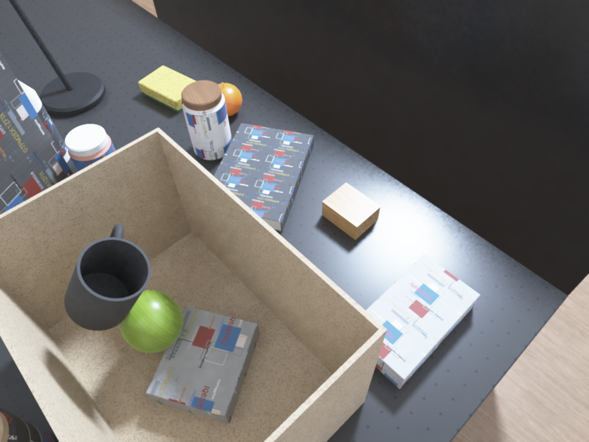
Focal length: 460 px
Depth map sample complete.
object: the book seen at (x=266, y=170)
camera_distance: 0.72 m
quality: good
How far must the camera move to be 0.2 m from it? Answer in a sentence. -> It works out to 0.52 m.
